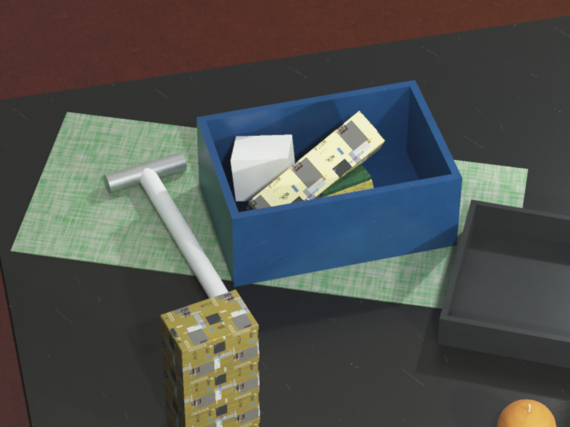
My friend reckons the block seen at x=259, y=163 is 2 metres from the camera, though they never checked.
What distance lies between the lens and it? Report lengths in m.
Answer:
approx. 2.57 meters
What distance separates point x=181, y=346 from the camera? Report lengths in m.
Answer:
approx. 2.22 meters
